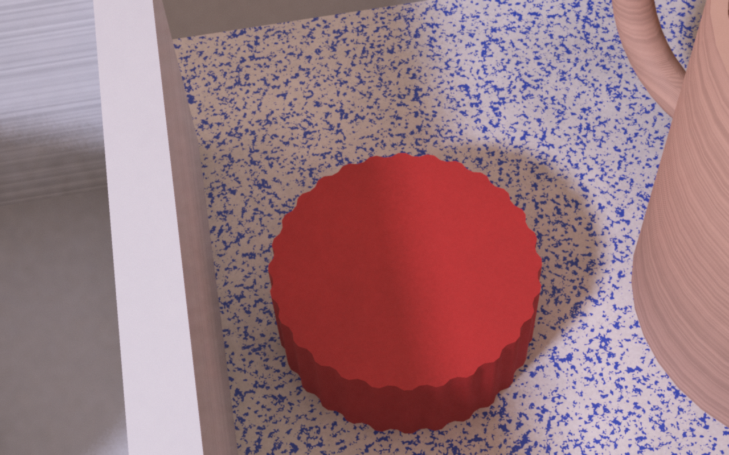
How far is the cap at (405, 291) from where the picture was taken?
274mm
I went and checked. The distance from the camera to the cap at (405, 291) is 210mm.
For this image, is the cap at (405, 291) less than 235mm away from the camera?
yes
